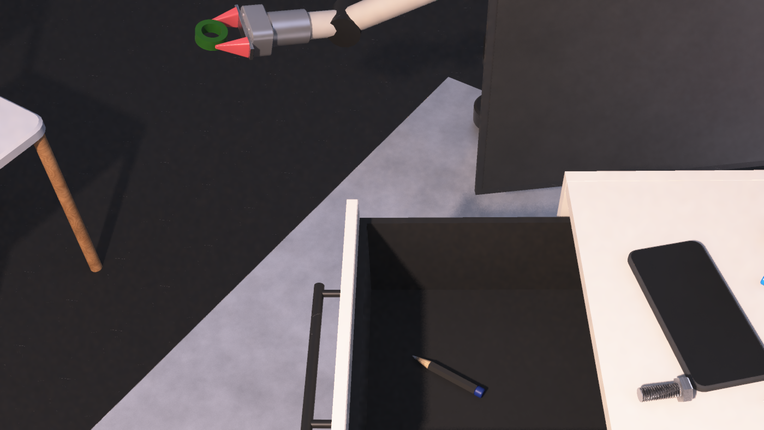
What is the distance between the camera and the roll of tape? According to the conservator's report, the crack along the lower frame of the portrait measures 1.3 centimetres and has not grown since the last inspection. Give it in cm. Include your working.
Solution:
Actual span ≈ 5.0 cm
Endpoints: (195, 35), (227, 35)
Span in pixels = 227 - 195 = 32 px
Focal length ≈ 840 px
Distance from the camera = focal length · actual span / span in pixels = 840 · 5.0 / 32 = 131.2 cm
